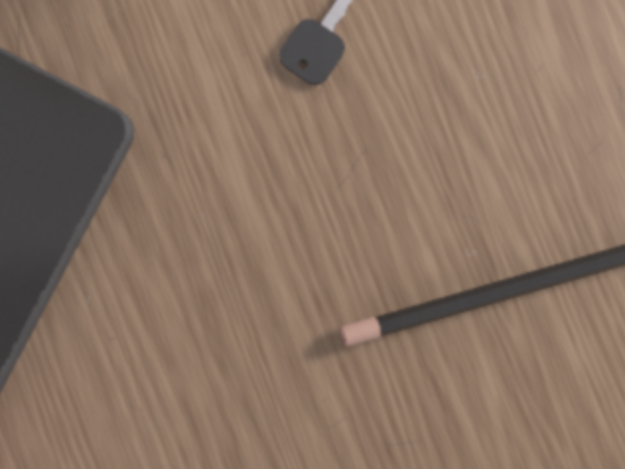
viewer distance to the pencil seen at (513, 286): 0.222m.
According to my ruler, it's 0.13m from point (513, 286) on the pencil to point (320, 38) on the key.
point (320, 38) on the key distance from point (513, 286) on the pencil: 0.13m.
